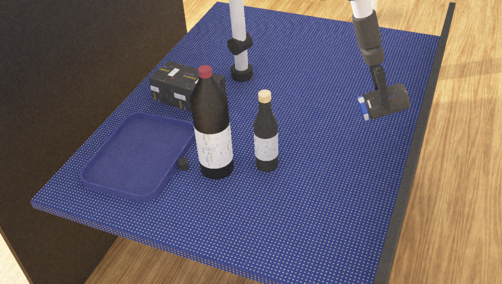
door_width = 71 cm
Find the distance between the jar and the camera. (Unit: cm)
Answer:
Approx. 126 cm.
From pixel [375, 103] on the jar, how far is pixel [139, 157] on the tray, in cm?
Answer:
Approx. 63 cm.
